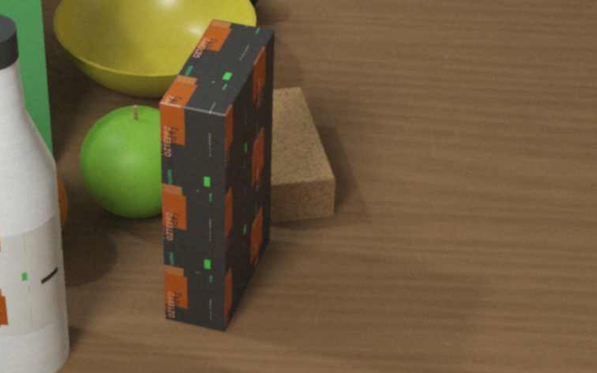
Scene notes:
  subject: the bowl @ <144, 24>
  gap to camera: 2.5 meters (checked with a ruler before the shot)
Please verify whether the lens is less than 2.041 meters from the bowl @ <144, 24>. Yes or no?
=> No.
